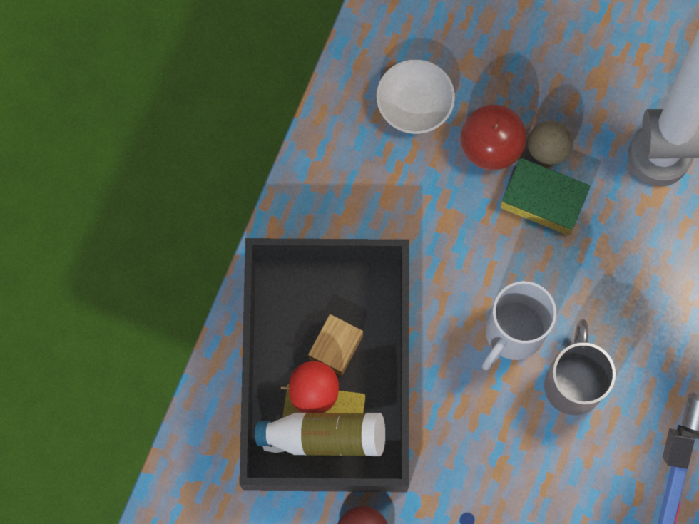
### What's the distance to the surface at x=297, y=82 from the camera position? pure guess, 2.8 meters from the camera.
About 3 meters from the camera.

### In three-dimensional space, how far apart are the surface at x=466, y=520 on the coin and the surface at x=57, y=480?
Around 1.1 meters.

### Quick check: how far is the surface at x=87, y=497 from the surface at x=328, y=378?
That's roughly 1.1 meters.

